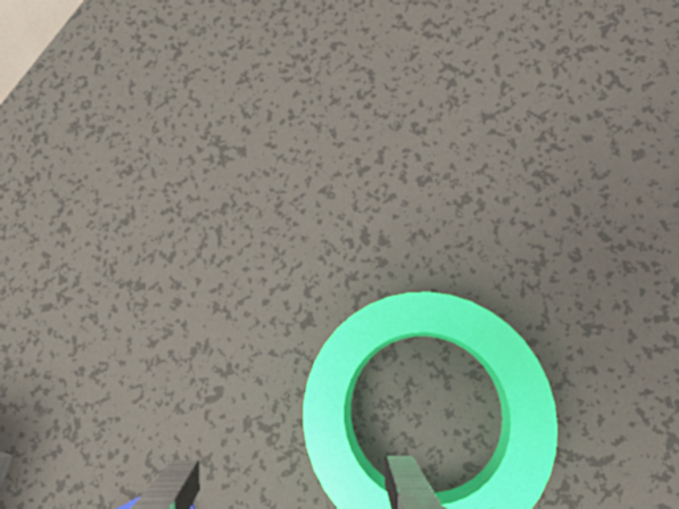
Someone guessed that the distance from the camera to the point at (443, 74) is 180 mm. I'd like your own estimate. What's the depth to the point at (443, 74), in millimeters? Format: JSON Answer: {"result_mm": 287}
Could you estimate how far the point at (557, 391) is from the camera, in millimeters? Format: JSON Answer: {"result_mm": 235}
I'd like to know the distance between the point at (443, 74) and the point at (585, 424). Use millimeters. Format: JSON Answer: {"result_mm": 206}
